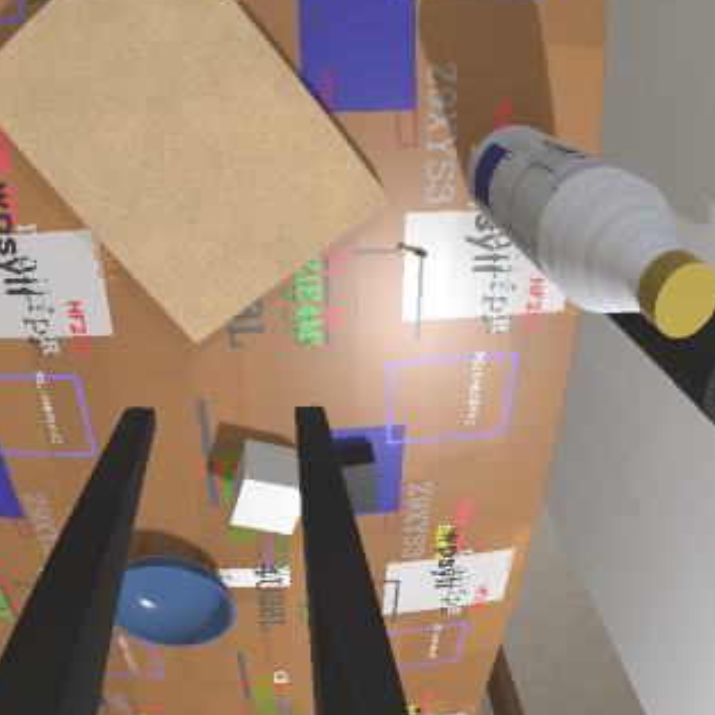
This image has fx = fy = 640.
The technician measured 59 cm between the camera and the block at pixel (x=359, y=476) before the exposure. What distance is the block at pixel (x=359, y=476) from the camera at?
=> 59 cm
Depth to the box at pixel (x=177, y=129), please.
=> 41.1 cm
